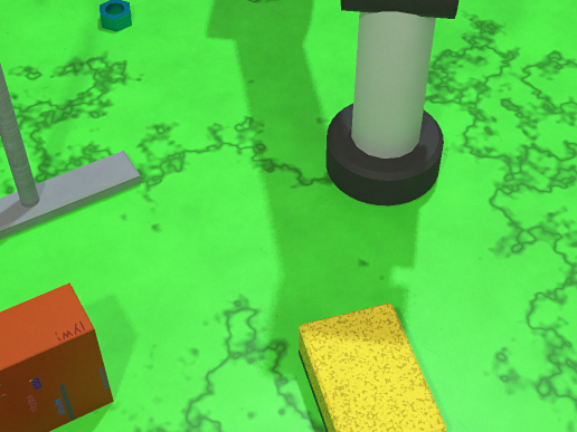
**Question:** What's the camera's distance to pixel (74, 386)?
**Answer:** Approximately 607 millimeters

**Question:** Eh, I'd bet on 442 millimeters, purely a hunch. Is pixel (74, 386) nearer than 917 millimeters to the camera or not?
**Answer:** Yes

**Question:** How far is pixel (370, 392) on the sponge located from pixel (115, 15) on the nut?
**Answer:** Approximately 429 millimeters

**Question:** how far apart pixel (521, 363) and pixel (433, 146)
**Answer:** Approximately 172 millimeters

